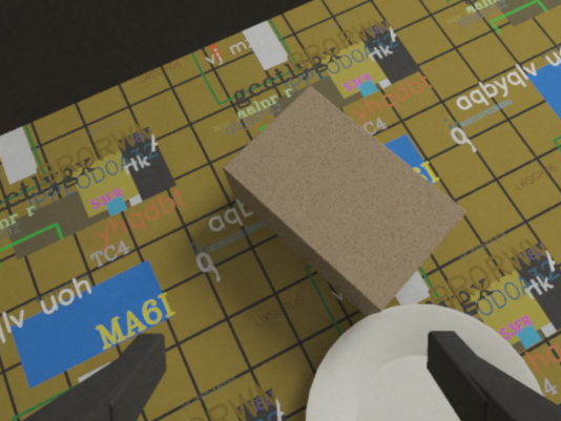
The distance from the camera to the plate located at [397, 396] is 29.7 centimetres.
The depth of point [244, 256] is 33.4 centimetres.
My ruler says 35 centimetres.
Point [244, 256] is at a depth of 35 centimetres.
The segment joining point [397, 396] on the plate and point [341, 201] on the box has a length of 15.5 centimetres.
